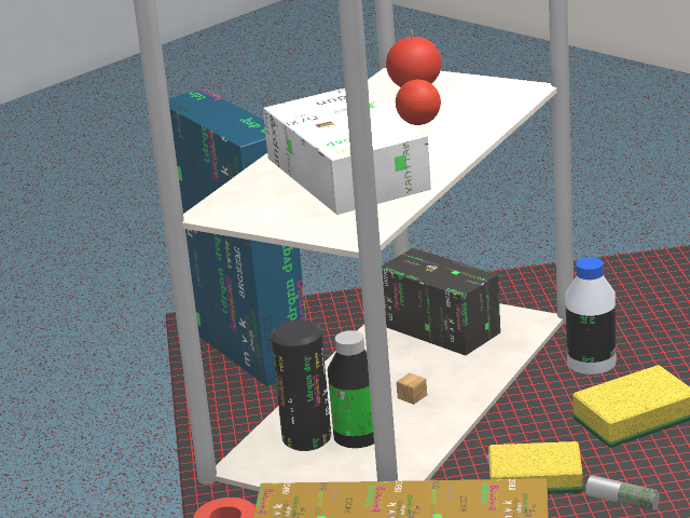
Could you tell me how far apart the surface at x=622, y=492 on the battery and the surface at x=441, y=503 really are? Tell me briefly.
About 0.19 metres, straight-line.
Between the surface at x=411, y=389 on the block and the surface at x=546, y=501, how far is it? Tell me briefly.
Straight line: 0.31 metres.
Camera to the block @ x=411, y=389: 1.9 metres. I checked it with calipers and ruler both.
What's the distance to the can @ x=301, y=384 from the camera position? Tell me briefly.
1.8 metres.
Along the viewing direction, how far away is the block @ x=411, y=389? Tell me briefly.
1.9 metres.
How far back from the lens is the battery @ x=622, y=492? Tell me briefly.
It's 1.71 metres away.
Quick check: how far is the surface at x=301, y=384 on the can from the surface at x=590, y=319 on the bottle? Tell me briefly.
0.34 metres
